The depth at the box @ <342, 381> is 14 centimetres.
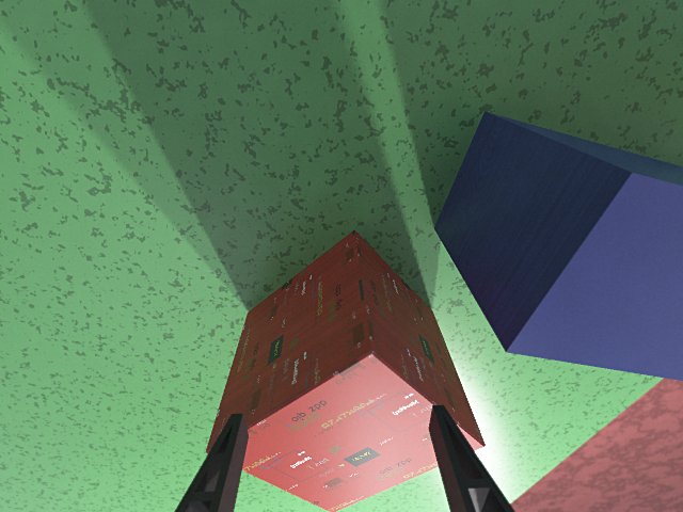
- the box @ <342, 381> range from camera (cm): 14
